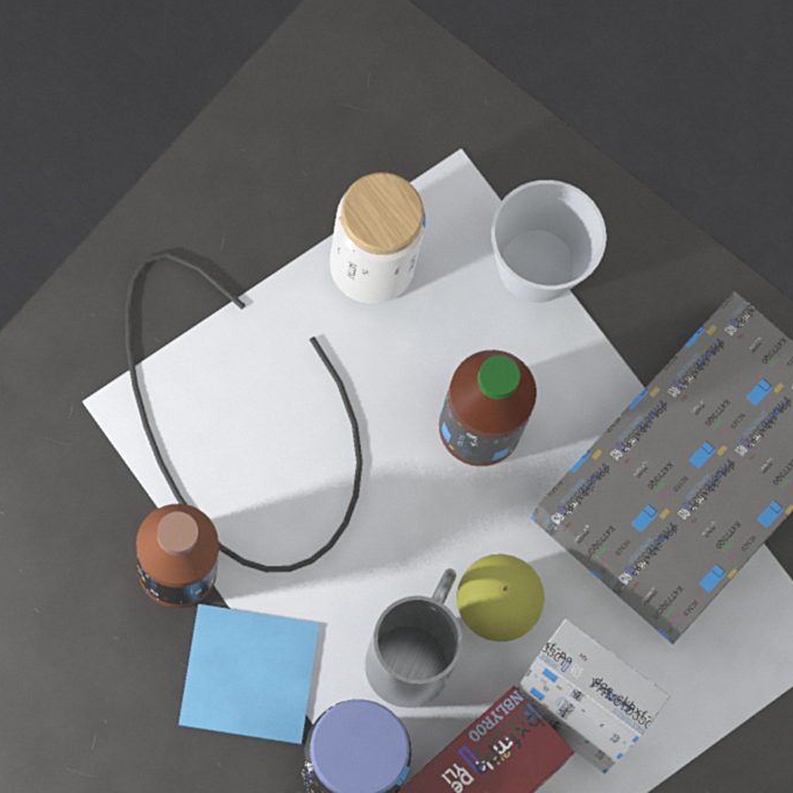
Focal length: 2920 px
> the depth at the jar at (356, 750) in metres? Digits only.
2.13
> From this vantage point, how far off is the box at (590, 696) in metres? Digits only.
2.06
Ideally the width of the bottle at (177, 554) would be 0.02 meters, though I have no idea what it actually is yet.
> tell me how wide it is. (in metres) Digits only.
0.06
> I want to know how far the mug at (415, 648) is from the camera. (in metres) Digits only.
2.25
